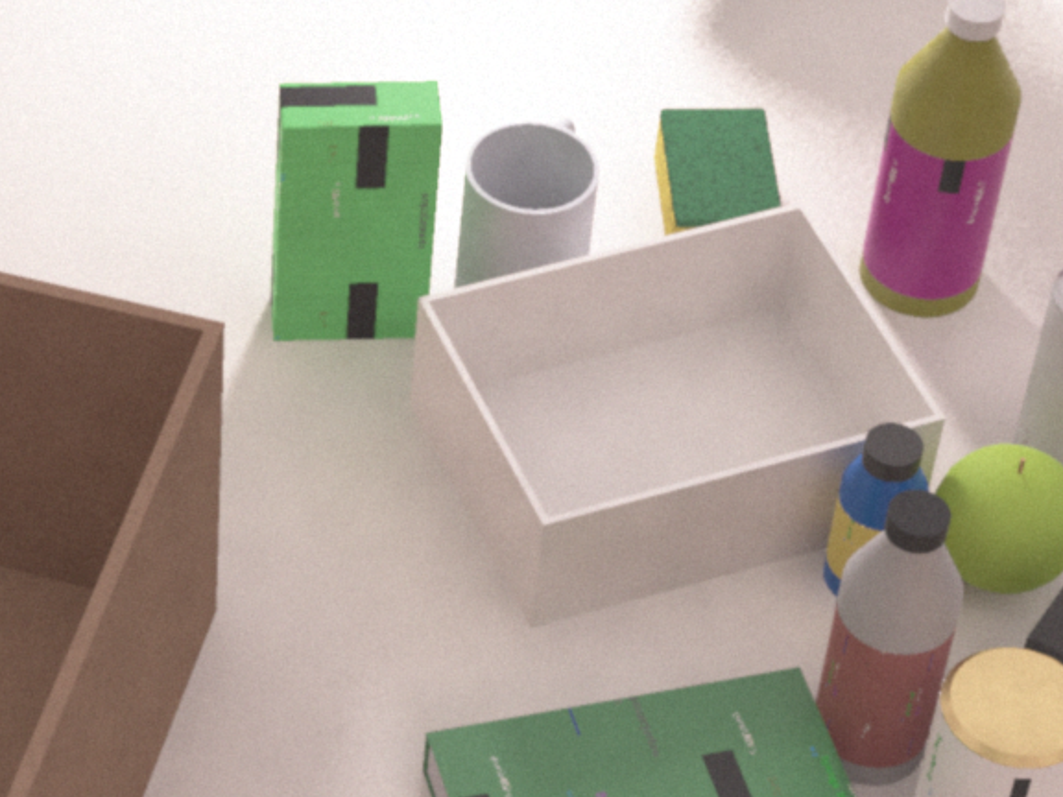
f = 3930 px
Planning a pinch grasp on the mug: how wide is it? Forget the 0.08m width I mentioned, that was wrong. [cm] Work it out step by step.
Distance ≈ 215.7 cm
Endpoints: (461, 198), (593, 210)
Size in the image = √((593 − 461)² + (210 − 198)²) = 133 px
True size = distance × size in the image / focal length = 215.7 × 133 / 3930 = 7.3 cm
